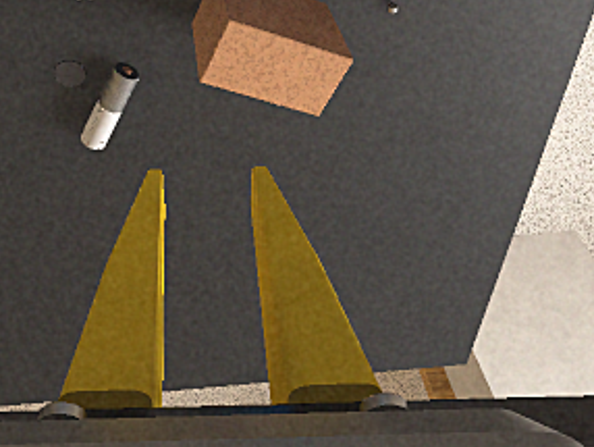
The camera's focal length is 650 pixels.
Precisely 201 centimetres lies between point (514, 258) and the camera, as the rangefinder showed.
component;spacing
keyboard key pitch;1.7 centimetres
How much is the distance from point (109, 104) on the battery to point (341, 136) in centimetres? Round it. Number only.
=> 18
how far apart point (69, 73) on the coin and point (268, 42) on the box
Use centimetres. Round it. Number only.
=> 15
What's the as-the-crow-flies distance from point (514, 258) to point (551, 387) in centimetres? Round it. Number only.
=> 40
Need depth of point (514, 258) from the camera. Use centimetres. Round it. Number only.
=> 201
